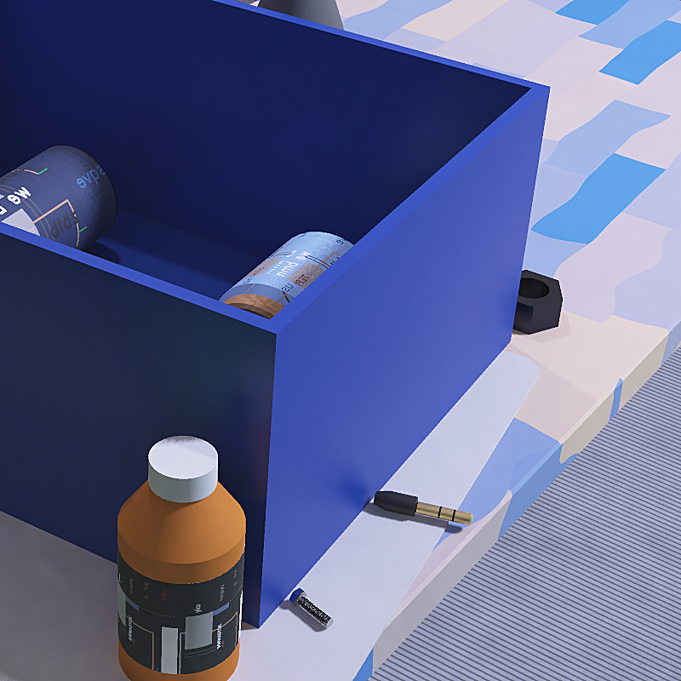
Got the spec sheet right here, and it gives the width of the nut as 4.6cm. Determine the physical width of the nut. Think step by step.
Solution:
Real span ≈ 4.6 cm (given)
Answer: 4.6 cm
